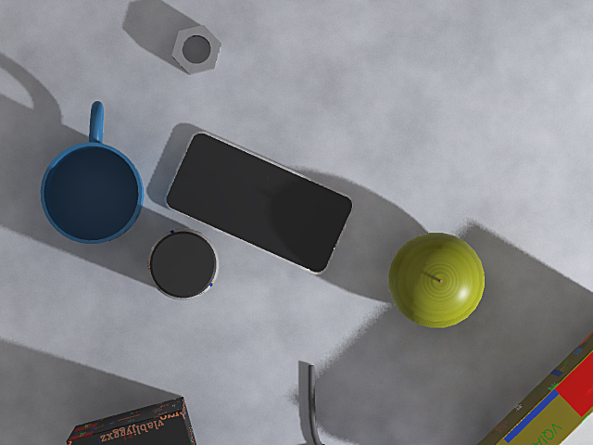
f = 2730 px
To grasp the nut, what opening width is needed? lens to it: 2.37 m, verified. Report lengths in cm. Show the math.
Distance from the camera = 237.0 cm, as given
Edges: (176, 44), (216, 55)
Apparent size = √((216 − 176)² + (55 − 44)²) = 41 px
Actual size = distance from the camera × apparent size / focal length = 237.0 × 41 / 2730 = 3.6 cm
